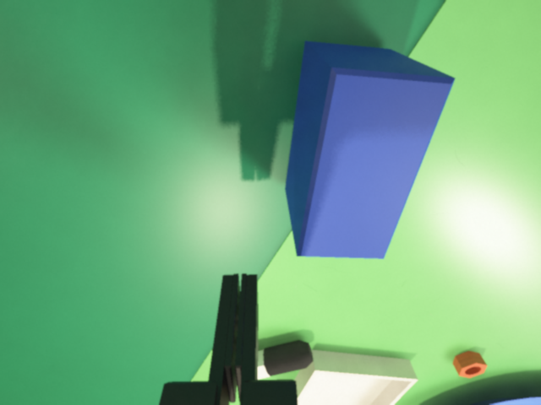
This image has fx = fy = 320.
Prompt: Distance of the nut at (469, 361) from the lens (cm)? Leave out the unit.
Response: 24.4

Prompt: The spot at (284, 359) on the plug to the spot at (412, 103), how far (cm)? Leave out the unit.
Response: 18.9

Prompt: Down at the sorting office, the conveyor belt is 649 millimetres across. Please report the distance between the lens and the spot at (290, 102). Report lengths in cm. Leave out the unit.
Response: 13.3

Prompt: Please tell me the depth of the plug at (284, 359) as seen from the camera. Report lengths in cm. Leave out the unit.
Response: 21.6

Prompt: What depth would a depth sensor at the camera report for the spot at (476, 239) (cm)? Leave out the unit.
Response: 18.2

